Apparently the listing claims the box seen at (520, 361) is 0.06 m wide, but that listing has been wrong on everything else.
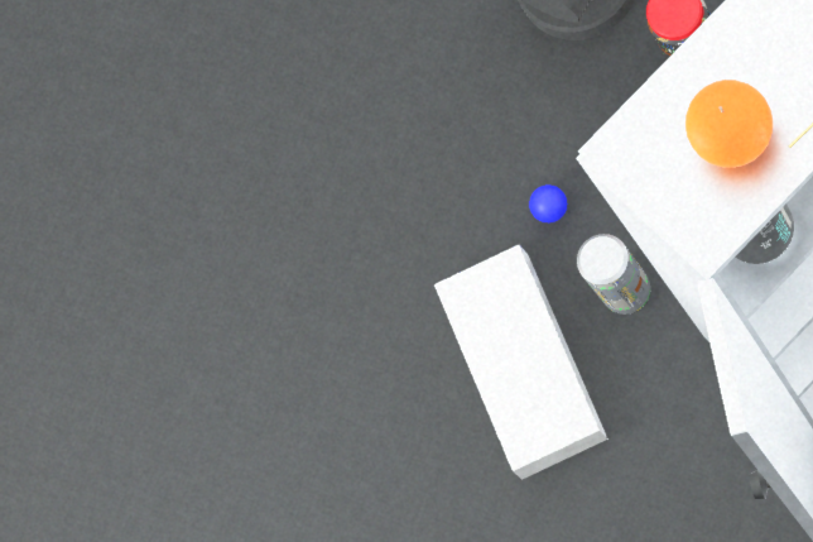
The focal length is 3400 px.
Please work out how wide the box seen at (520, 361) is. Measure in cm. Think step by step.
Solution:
Distance ≈ 352.1 cm
Edges: (476, 381), (564, 342)
Apparent size = √((564 - 476)² + (381 - 342)²) = 96 px
Real size = distance · apparent size / focal length = 352.1 · 96 / 3400 = 9.9 cm
